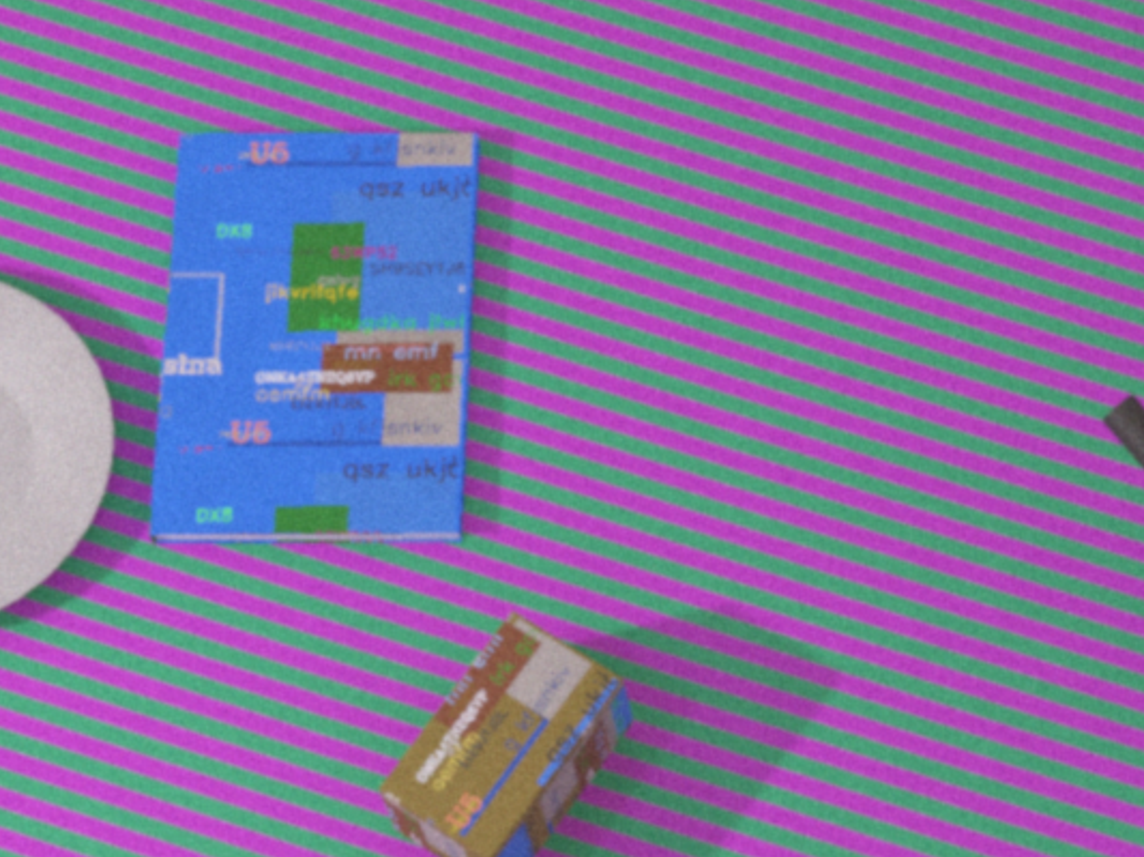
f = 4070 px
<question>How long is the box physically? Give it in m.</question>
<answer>around 0.13 metres</answer>
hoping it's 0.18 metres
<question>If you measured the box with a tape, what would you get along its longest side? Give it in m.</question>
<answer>around 0.13 metres</answer>
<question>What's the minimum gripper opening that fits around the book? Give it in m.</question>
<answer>around 0.17 metres</answer>
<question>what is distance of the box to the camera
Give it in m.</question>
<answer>around 2.13 metres</answer>
